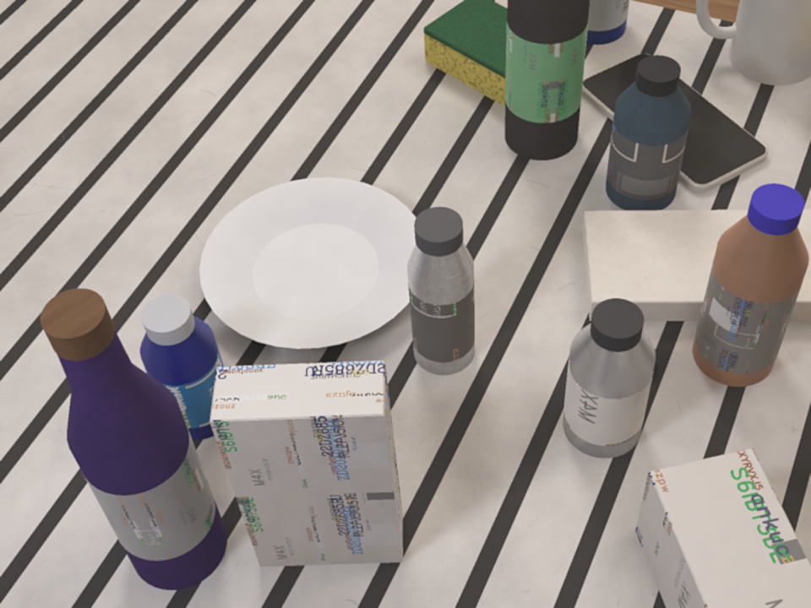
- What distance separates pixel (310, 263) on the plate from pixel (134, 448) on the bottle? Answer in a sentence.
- In the real scene, pixel (310, 263) on the plate and pixel (134, 448) on the bottle are separated by 296 mm, point to point.
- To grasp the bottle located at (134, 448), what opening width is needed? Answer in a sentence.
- The width of the bottle located at (134, 448) is 57 mm.
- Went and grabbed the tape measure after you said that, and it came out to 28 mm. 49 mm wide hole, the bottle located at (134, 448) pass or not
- yes
